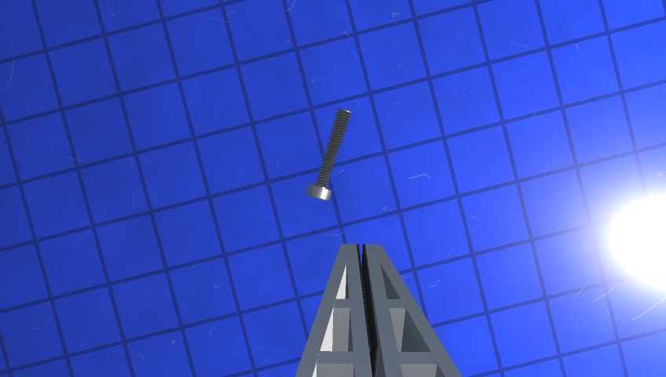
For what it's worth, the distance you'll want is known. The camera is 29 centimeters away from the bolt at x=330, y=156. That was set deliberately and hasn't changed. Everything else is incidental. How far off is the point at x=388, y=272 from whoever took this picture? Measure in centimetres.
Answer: Around 9.1 centimeters
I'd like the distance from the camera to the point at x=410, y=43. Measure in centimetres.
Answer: Around 29.8 centimeters
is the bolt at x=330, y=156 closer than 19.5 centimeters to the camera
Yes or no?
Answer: No
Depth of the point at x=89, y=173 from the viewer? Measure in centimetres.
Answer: Around 30.1 centimeters
